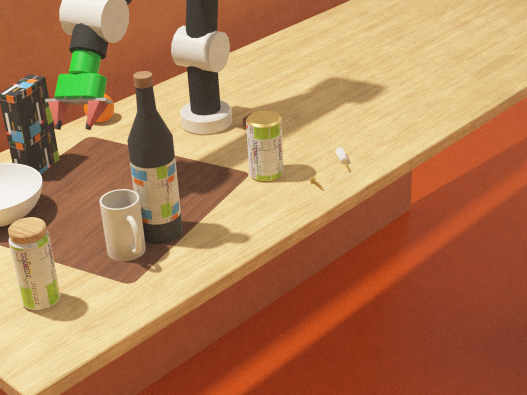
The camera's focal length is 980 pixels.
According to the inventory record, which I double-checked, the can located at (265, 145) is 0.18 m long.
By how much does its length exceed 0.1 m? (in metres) That would be 0.08 m.
